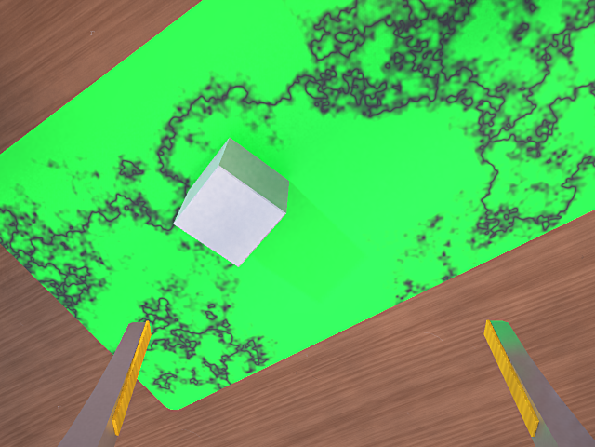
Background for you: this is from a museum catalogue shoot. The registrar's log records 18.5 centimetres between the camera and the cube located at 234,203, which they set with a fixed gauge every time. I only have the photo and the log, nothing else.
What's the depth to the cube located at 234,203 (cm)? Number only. 18.5
